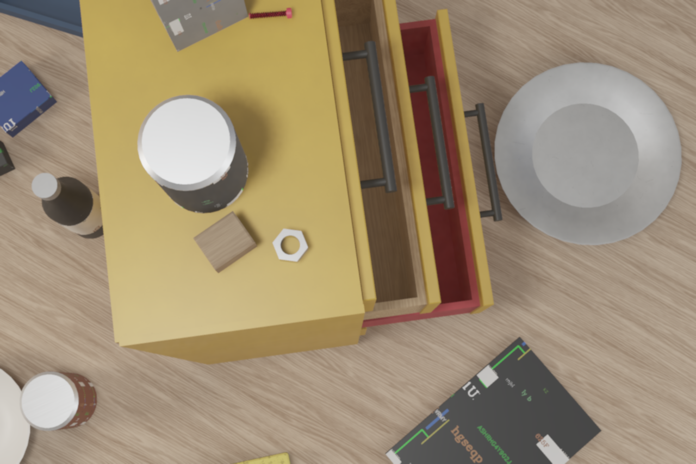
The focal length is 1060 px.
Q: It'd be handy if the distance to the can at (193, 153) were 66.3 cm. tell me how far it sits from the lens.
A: 79.1 cm
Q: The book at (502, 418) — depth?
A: 142.2 cm
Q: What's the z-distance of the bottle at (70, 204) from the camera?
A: 130.3 cm
